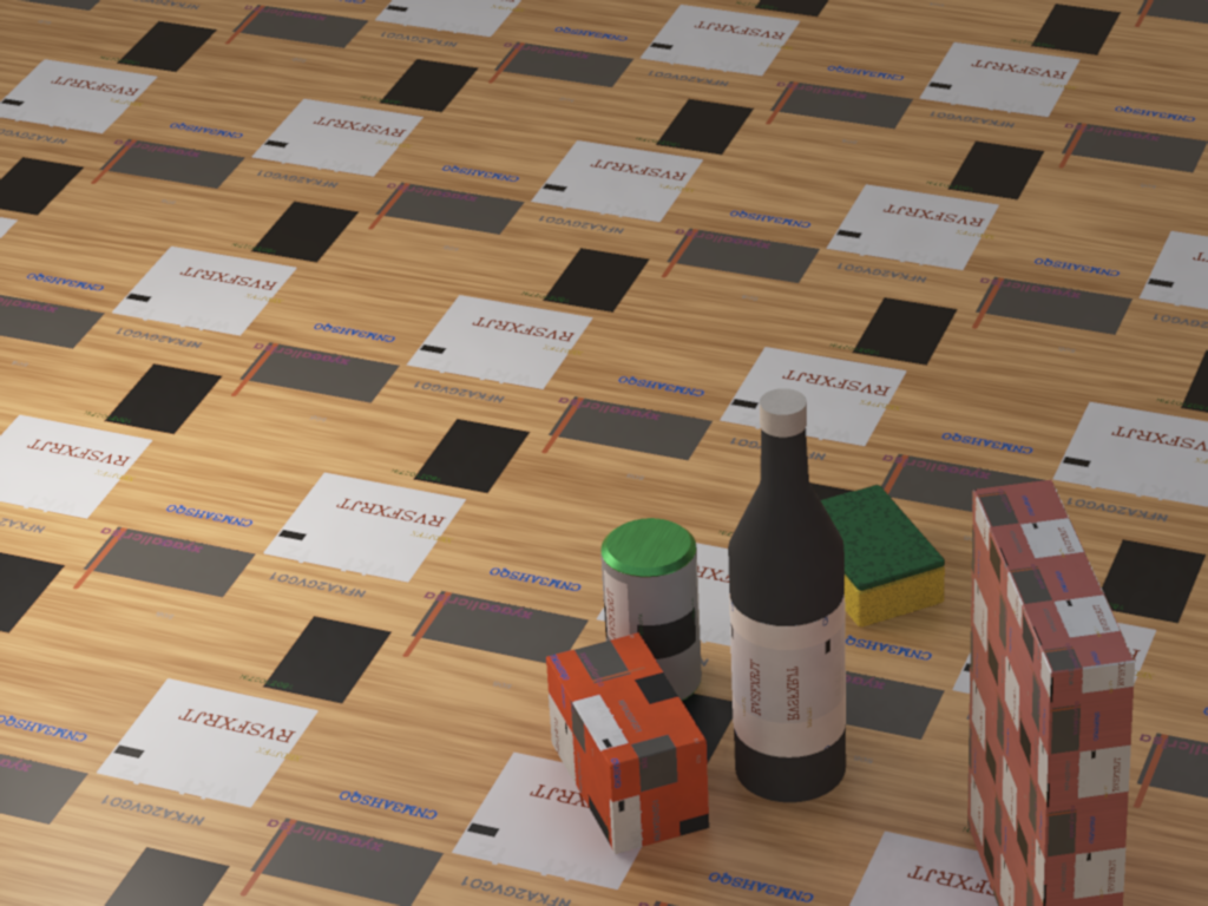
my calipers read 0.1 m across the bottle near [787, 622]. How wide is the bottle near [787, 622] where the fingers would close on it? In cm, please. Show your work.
Actual size: about 10.0 cm (given)
No estimate is needed, so the answer is 10.0 cm.
